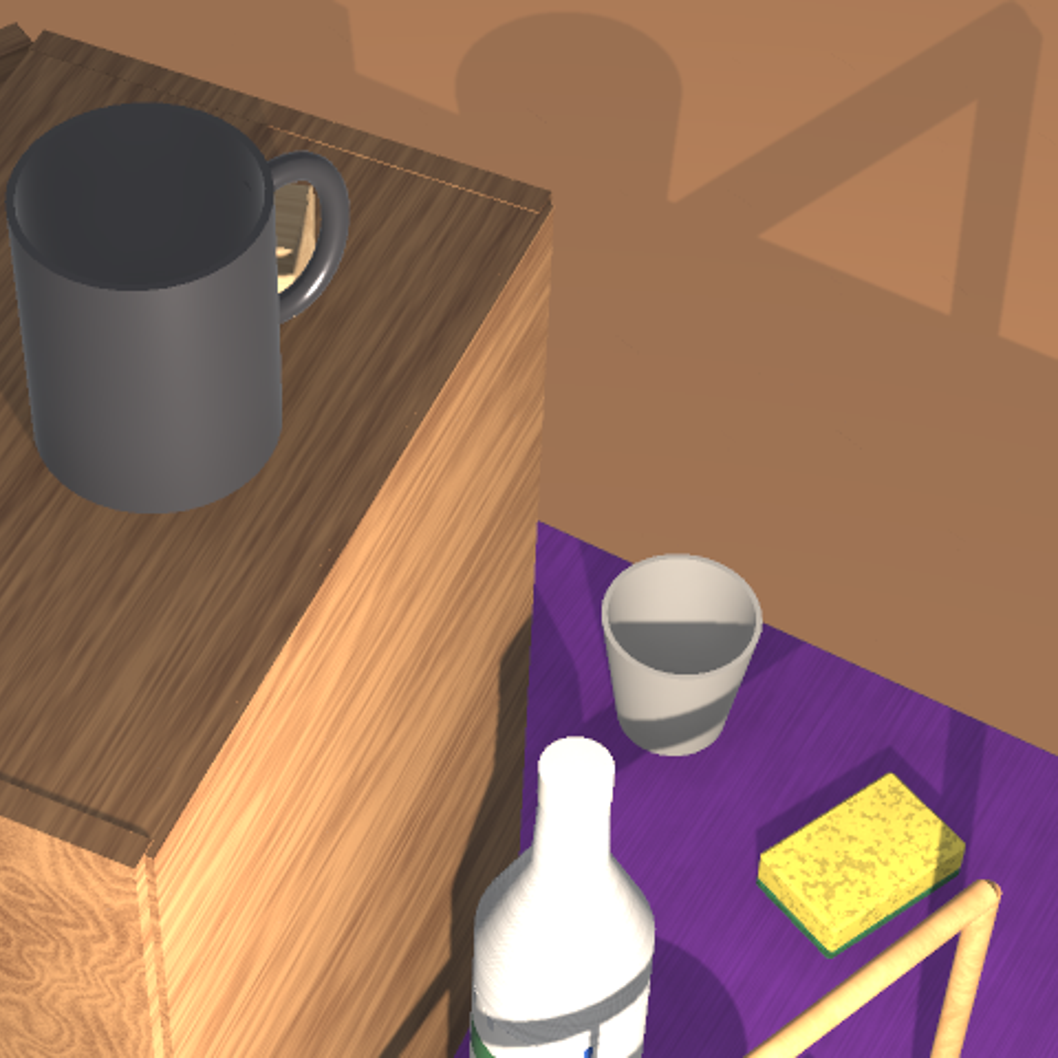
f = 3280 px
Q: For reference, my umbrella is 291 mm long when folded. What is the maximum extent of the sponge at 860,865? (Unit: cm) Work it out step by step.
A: Distance from the camera: about 160.2 cm
Opposite edges: (785, 912), (935, 815)
Apparent size = sqrt((935 - 785)^2 + (912 - 815)^2) = 179 px
Actual size = distance from the camera * apparent size / focal length = 160.2 * 179 / 3280 = 8.7 cm
